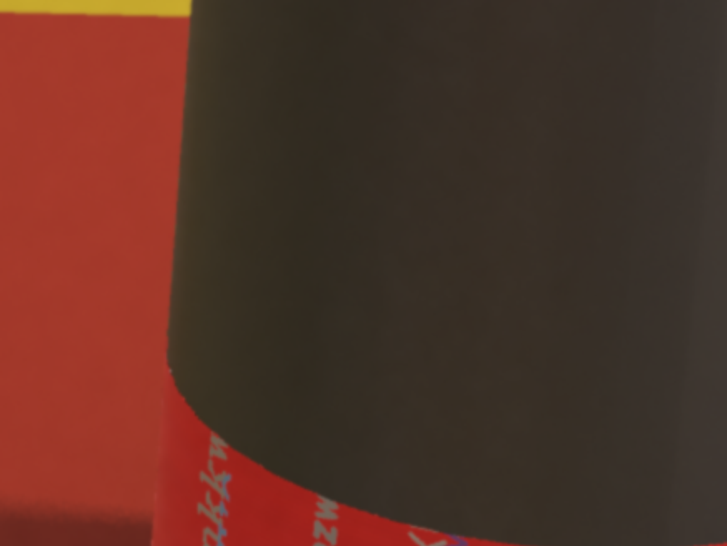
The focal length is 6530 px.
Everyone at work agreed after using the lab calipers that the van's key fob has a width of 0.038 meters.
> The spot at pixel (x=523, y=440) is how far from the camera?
approx. 0.699 meters
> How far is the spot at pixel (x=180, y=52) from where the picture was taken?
approx. 1.205 meters
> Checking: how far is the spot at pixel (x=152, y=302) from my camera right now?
approx. 1.109 meters
